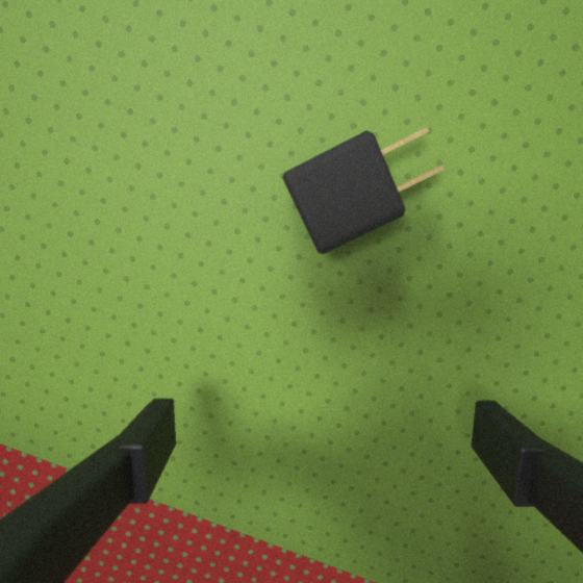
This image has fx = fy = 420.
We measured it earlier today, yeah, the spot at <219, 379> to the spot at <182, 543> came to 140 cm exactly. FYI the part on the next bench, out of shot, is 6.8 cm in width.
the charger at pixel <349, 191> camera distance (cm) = 16.6
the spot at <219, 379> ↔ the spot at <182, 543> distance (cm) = 140
